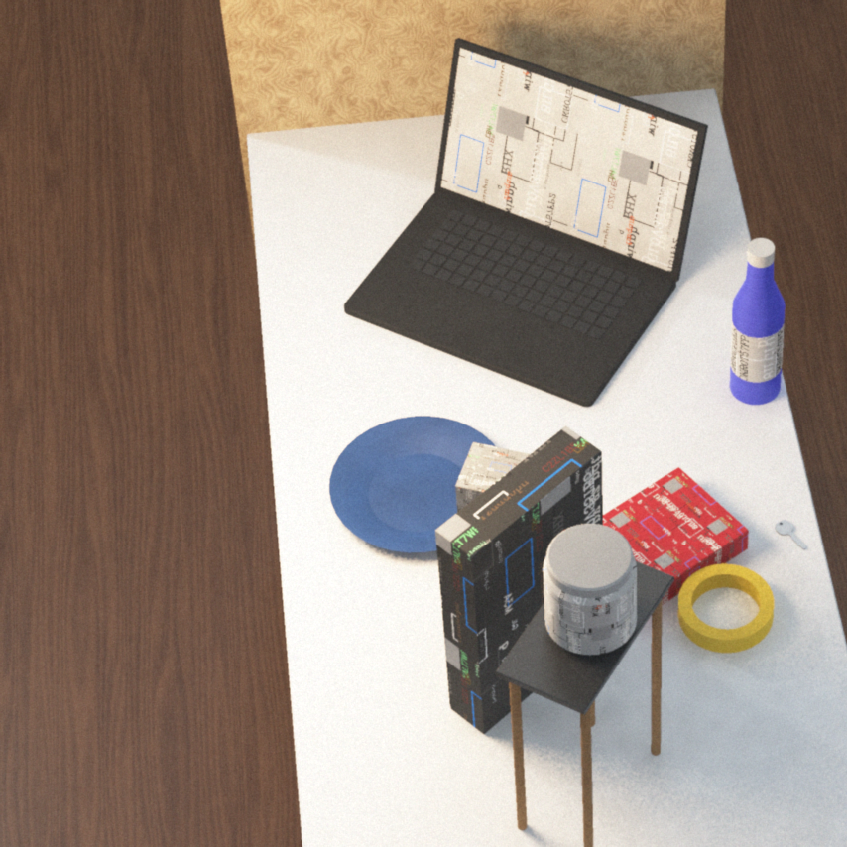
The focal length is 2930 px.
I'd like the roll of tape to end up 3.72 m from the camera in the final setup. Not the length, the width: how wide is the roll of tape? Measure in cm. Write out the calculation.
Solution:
Distance ~ 319.6 cm
Edges: (678, 608), (773, 608)
Apparent span = 773 - 678 = 95 px
Physical span = distance * apparent span / focal length = 319.6 * 95 / 2930 = 10.4 cm
